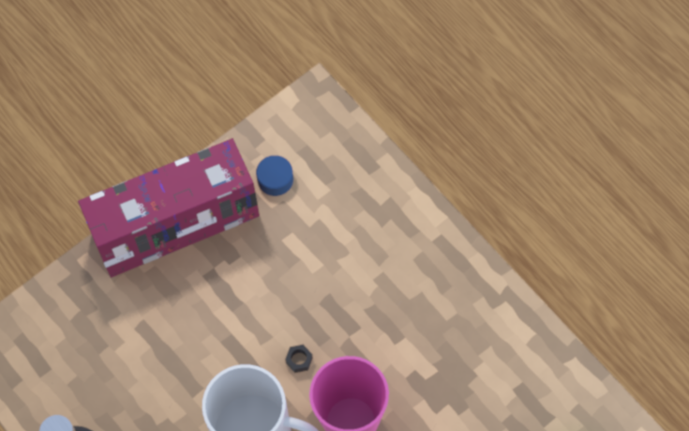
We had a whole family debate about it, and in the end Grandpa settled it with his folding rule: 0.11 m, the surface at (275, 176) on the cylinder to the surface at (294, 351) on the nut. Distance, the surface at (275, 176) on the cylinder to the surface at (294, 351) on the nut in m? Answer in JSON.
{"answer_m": 0.11}

